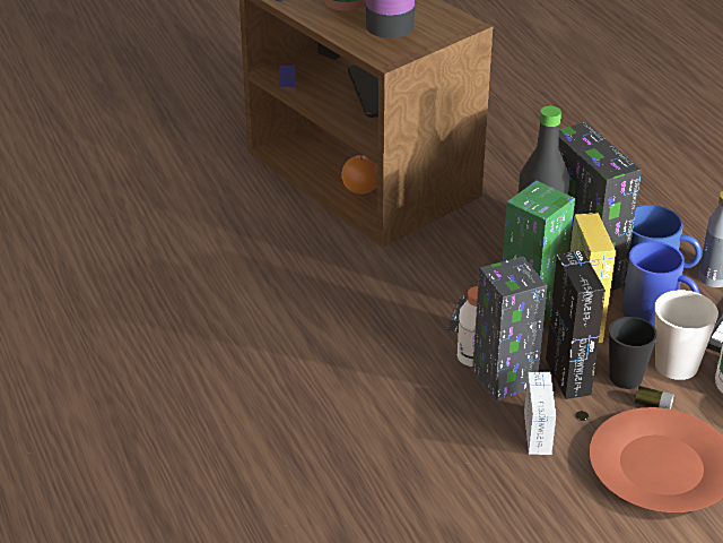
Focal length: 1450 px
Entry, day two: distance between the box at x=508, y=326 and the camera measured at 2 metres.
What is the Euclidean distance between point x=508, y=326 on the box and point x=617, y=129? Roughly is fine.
0.8 metres
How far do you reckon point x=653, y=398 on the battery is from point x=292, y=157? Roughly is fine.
0.8 metres
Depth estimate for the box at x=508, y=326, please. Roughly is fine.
2 metres
